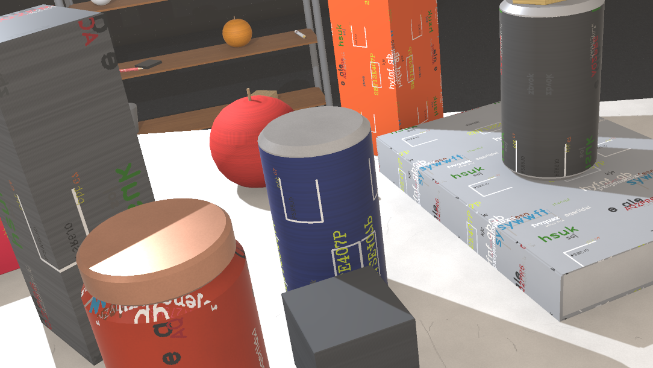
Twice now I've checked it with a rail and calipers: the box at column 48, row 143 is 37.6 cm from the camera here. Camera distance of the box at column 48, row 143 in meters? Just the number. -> 0.376
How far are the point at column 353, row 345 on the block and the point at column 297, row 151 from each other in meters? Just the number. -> 0.107
